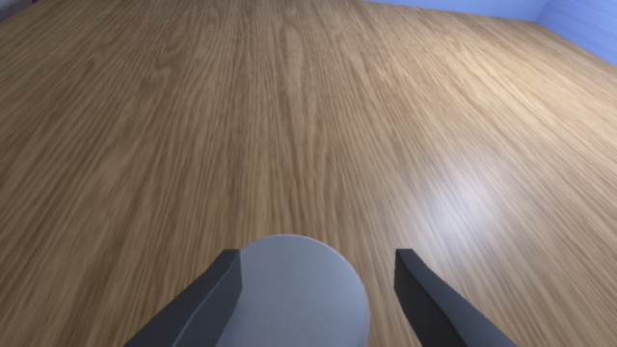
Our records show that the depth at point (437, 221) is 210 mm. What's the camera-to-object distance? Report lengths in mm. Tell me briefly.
Point (437, 221) is at a depth of 210 mm.
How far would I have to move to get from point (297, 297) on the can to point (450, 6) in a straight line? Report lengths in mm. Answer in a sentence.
The straight-line distance between point (297, 297) on the can and point (450, 6) is 684 mm.
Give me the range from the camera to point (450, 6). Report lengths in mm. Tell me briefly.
The range from the camera to point (450, 6) is 625 mm.
